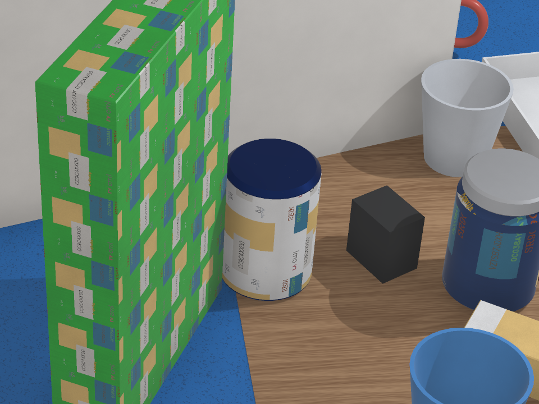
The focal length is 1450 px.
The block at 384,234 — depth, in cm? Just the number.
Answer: 113.7
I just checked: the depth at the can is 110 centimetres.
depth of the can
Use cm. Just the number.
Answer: 110
